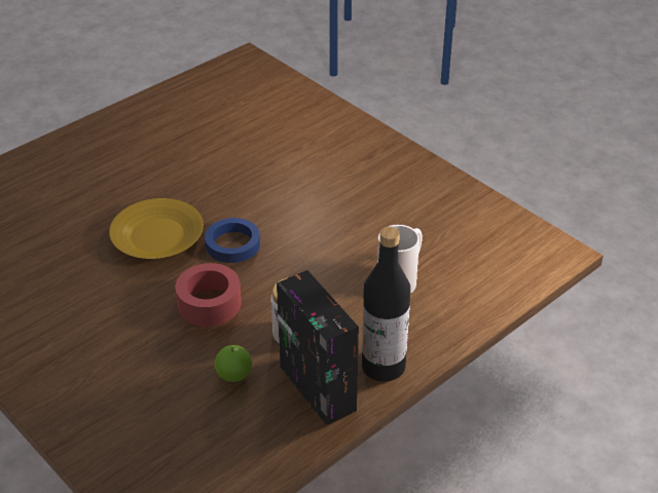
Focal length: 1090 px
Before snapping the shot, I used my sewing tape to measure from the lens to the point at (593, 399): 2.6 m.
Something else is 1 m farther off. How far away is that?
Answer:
3.6 m
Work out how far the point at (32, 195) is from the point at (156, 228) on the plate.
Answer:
around 0.29 m
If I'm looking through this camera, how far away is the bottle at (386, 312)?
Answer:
around 1.72 m
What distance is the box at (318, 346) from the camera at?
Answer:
around 1.66 m
